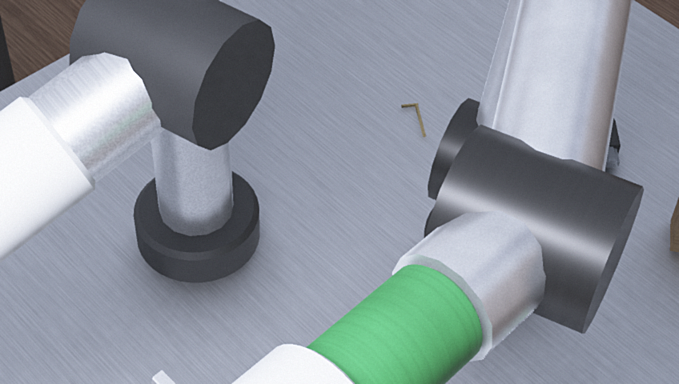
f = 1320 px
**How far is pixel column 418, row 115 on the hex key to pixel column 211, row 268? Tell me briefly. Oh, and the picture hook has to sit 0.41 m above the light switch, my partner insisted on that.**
Looks like 0.235 m.

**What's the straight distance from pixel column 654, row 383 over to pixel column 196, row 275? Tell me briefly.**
Estimated: 0.335 m.

